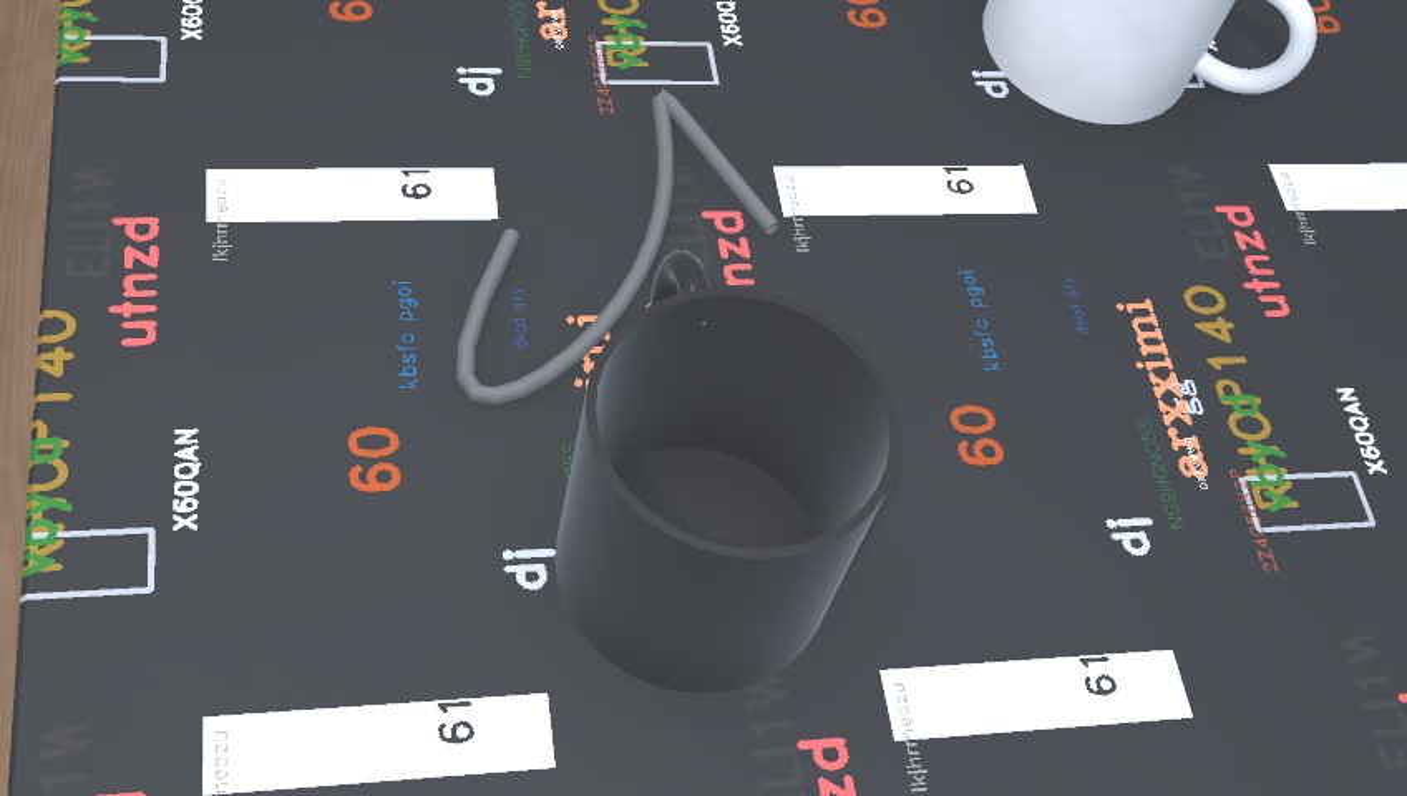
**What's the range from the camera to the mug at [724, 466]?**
596 millimetres

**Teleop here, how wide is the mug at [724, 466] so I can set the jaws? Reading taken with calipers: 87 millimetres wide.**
87 millimetres

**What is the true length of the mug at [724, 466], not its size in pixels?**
126 millimetres

